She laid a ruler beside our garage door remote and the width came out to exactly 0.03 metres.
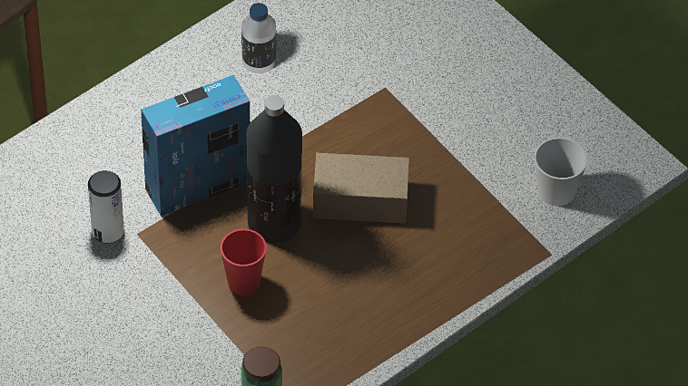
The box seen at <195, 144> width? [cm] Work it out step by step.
Distance from the camera ≈ 470.3 cm
Opposite edges: (144, 165), (248, 126)
Size in the image = √((248 − 144)² + (165 − 126)²) = 111 px
Focal length ≈ 2910 px
Real size = distance from the camera × size in the image ÷ focal length = 470.3 × 111 ÷ 2910 = 17.9 cm
